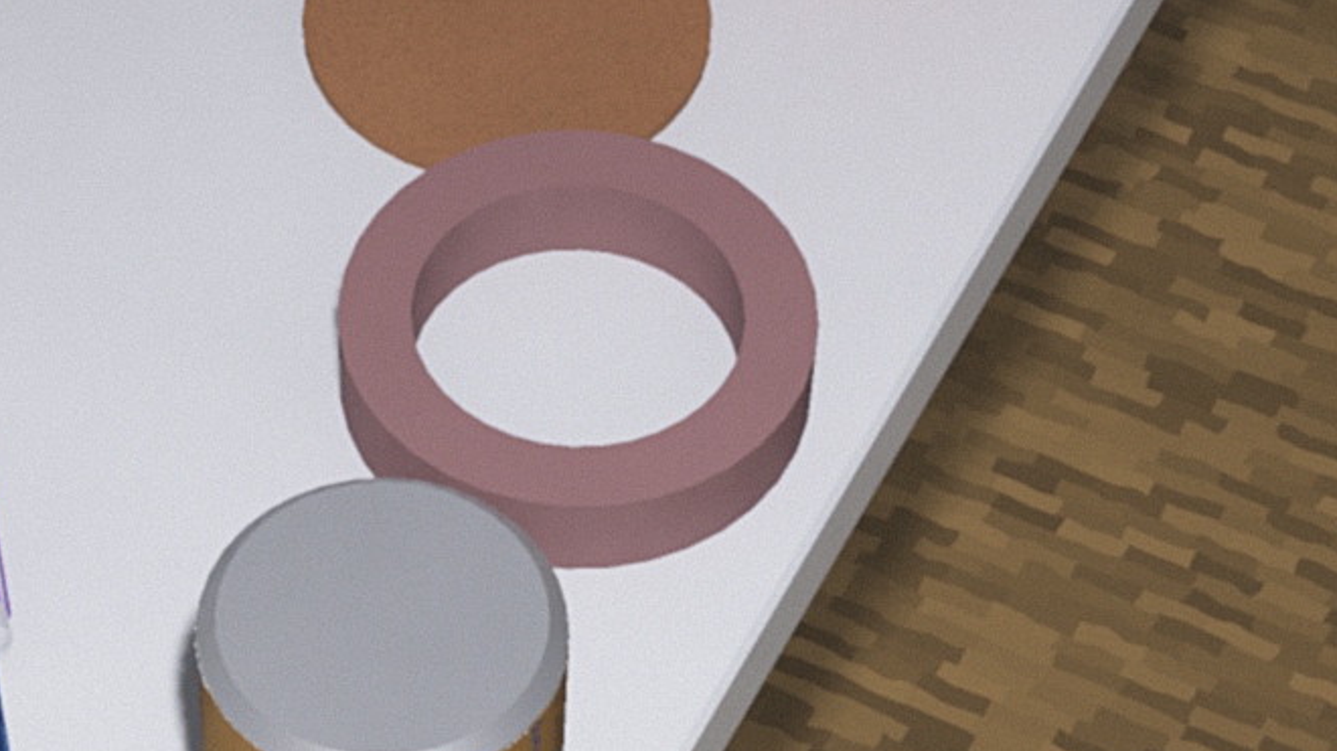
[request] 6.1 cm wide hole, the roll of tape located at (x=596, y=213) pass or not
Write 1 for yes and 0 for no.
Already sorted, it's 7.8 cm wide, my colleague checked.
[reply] 0
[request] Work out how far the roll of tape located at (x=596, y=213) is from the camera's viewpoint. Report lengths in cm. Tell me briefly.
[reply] Depth: 85 cm.
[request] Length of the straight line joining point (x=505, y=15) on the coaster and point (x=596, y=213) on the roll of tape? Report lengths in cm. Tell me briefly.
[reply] 5.4 cm
